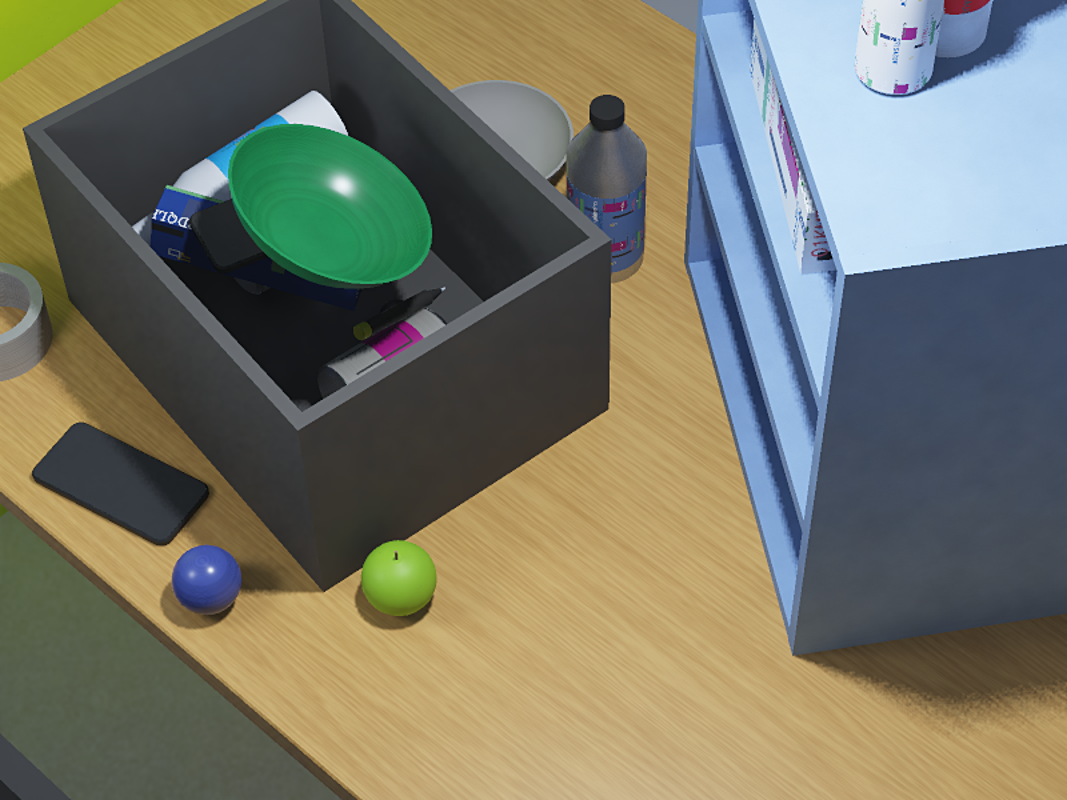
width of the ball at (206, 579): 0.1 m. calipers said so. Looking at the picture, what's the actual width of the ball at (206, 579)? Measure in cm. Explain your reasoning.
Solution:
Real size = 10.0 cm (from the question)
So the width is 10.0 cm.
